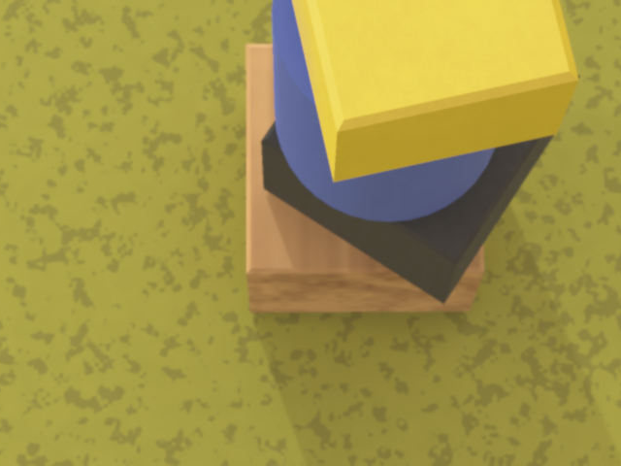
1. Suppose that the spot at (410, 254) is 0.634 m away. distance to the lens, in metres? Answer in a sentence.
The depth of the spot at (410, 254) is 0.634 m.
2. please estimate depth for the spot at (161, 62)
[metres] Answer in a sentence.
In camera coordinates, the spot at (161, 62) has a depth of 0.739 m.
